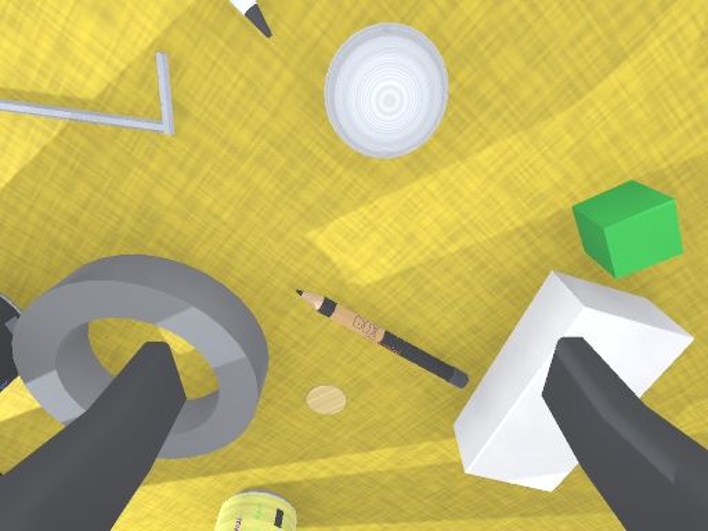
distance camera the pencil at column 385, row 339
about 18.7 centimeters
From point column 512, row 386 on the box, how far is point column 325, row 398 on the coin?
about 9.9 centimeters
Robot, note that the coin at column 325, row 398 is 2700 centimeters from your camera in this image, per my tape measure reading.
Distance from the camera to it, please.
It looks closer to 21.6 centimeters, so I'd double-check that 2700 centimeters.
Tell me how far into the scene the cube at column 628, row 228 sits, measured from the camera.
about 14 centimeters
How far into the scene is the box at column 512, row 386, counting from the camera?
about 18 centimeters
